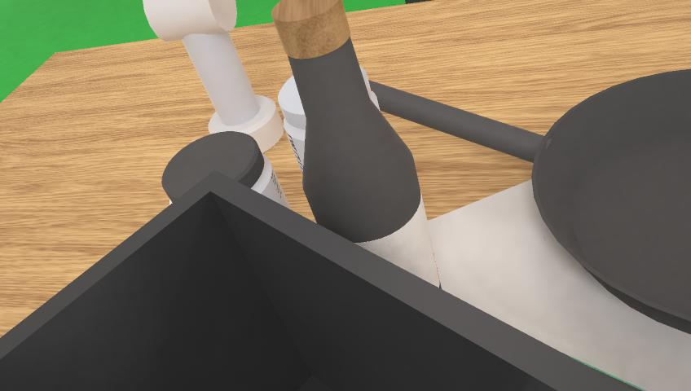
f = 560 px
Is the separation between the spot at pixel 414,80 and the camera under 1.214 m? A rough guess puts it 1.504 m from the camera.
yes
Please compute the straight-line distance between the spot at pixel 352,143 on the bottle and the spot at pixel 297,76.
0.039 m
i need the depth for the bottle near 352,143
0.258 m
